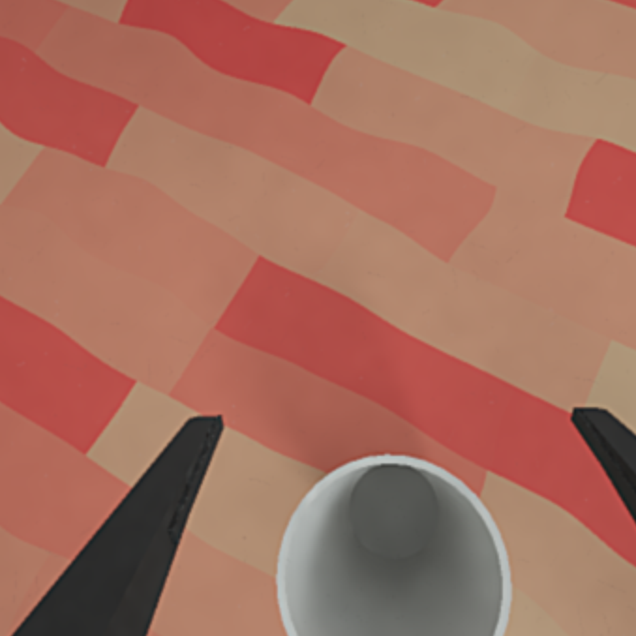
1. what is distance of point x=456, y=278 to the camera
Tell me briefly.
About 27.5 cm from the camera.
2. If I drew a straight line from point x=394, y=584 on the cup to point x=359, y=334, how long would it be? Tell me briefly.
Roughly 14.7 cm in a straight line.
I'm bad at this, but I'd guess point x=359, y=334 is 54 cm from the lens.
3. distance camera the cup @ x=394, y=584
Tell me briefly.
Its depth is about 21.7 cm.
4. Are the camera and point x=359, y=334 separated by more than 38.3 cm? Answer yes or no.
no
